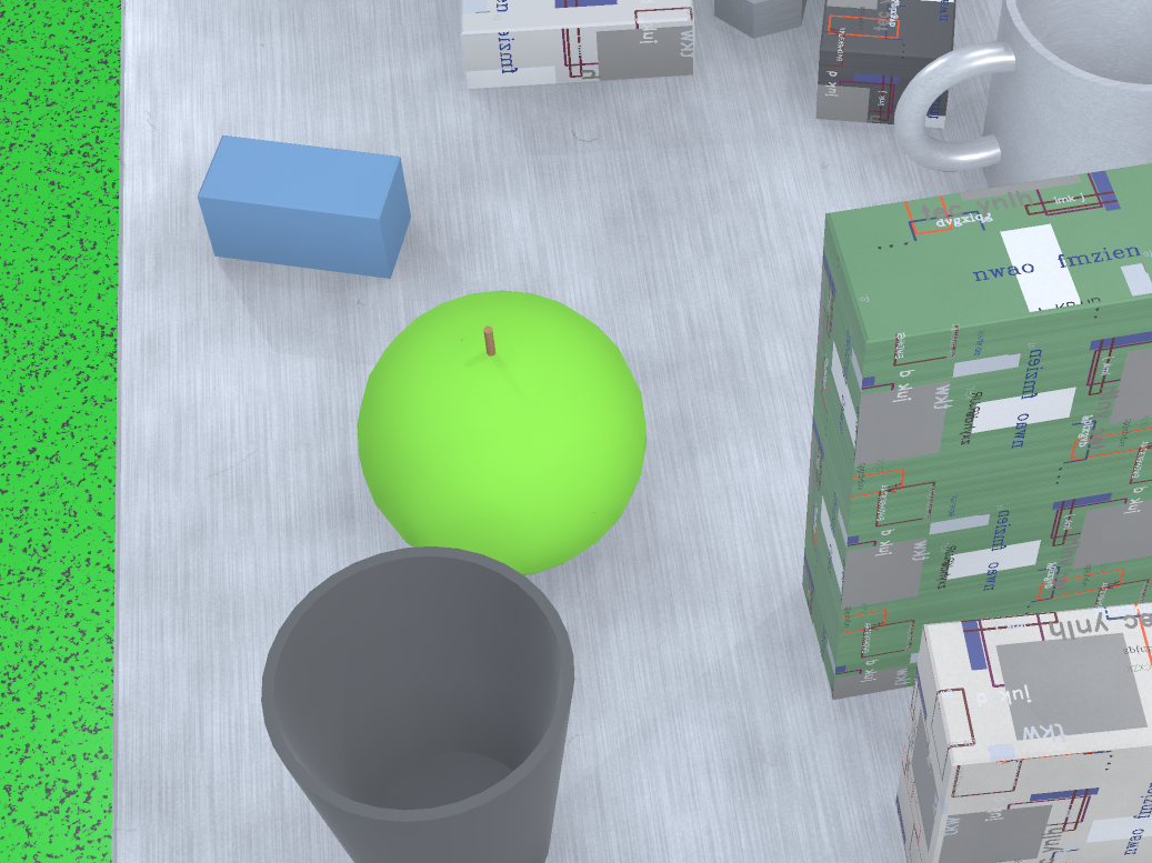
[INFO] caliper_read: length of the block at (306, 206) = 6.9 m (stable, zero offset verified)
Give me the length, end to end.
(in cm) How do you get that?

6.9 m can't be right, so I'll go by the picture.
Distance from the camera: about 69.7 cm
Opposite edges: (199, 193), (409, 219)
Size in pixels = sqrt((409 - 199)^2 + (219 - 193)^2) = 212 px
Focal length: about 2120 px
Real size = distance from the camera * size in pixels / focal length = 69.7 * 212 / 2120 = 7.0 cm
